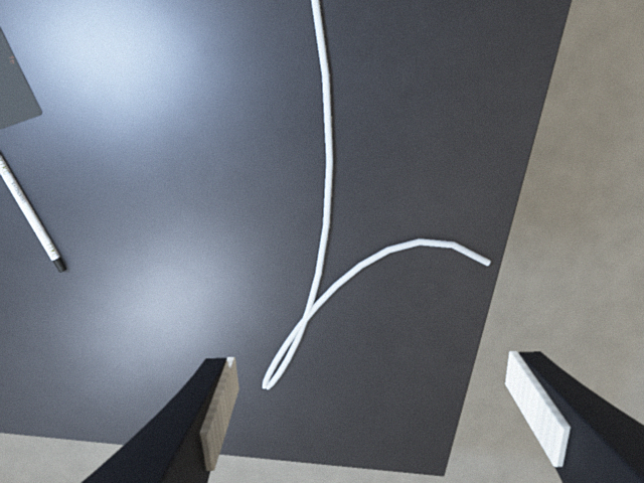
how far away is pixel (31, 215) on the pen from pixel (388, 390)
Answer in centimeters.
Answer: It's about 41.1 centimetres.
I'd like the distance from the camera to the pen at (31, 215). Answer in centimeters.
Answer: 42.1 centimetres.
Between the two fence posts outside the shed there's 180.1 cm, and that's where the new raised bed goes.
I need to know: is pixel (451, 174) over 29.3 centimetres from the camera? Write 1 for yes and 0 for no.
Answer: 1
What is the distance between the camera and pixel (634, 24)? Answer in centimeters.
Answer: I'd say 97.4 centimetres.
